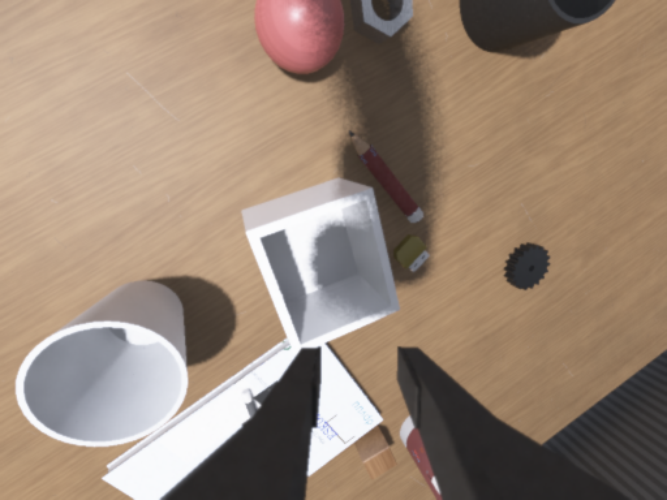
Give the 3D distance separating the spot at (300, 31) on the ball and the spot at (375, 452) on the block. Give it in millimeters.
380 mm
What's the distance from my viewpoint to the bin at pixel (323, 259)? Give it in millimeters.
292 mm
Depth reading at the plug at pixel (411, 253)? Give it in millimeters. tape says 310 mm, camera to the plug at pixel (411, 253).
310 mm
